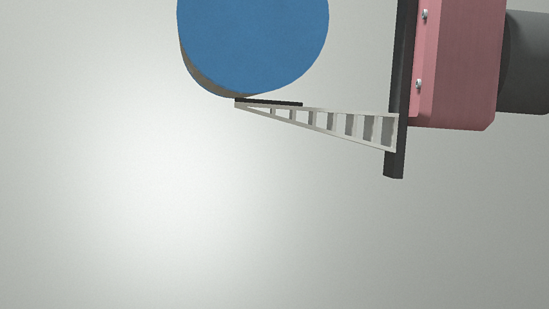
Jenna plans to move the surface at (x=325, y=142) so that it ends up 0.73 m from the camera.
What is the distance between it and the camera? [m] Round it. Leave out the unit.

0.61

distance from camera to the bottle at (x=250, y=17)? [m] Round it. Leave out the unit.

0.26

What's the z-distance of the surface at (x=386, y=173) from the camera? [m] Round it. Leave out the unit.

0.36

